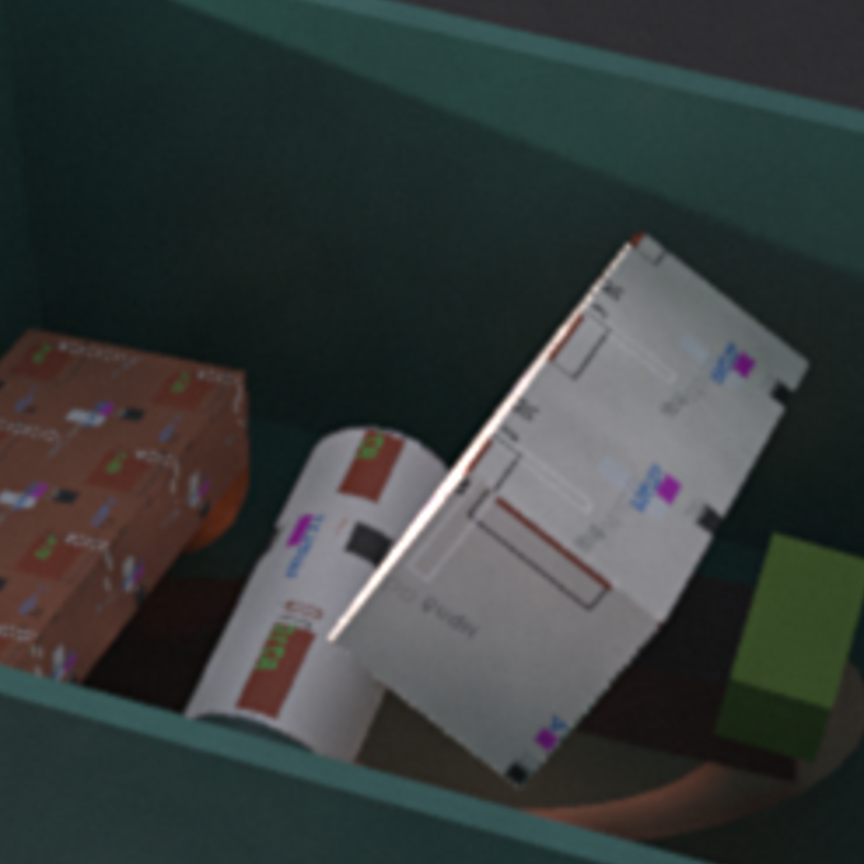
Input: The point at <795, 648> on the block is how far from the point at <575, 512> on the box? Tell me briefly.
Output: About 109 millimeters apart.
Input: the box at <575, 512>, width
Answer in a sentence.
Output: I'd estimate 70 millimeters.
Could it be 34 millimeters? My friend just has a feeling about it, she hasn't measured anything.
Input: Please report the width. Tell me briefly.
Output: Maybe 70 millimeters.
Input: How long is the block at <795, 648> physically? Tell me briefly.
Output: Somewhere around 64 millimeters.
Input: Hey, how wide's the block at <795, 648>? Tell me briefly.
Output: Around 31 millimeters, I'd say.
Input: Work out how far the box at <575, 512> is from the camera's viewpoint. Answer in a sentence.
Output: It's 1084 millimeters away.
